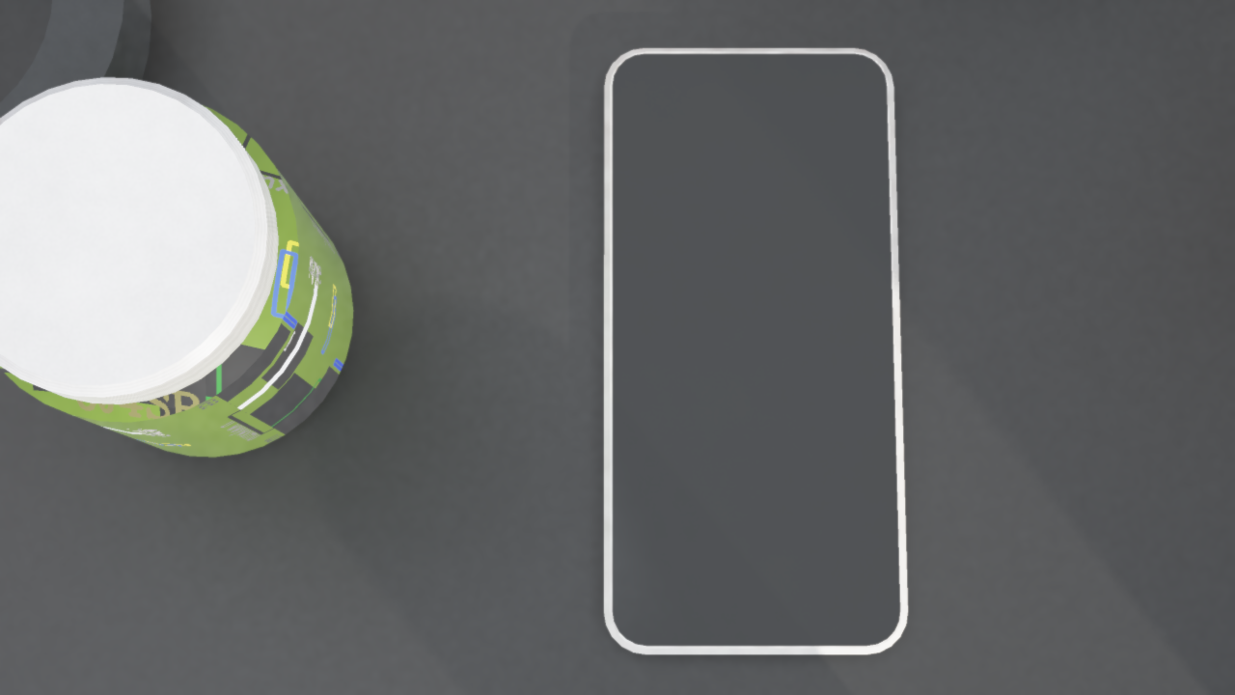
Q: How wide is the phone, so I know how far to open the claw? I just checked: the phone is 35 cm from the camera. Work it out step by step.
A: Depth ≈ 35.0 cm (from the question)
Endpoints: (604, 351), (900, 351)
Size in pixels = 900 - 604 = 296 px
Focal length ≈ 1710 px
Real size = depth * size in pixels / focal length = 35.0 * 296 / 1710 = 6.1 cm
